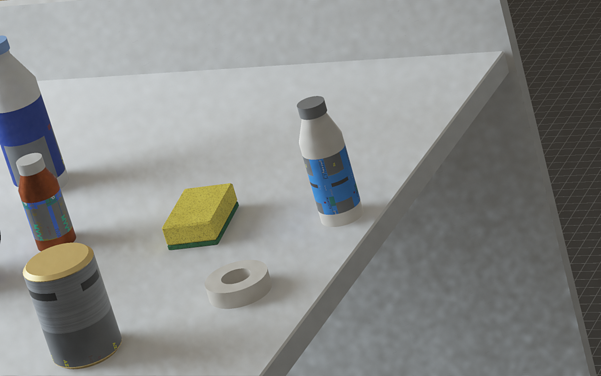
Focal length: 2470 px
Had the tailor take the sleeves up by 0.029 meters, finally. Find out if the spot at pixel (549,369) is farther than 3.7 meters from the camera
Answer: no
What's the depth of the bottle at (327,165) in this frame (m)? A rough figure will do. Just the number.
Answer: 2.6
